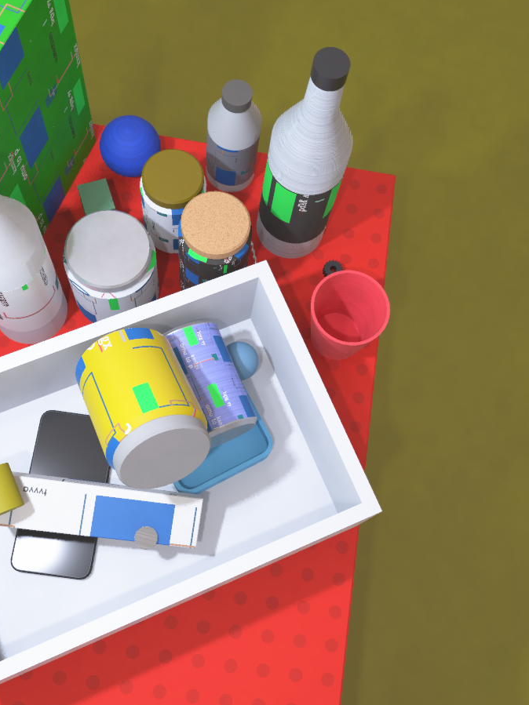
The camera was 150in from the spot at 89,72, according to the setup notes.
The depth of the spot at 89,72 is 150in.
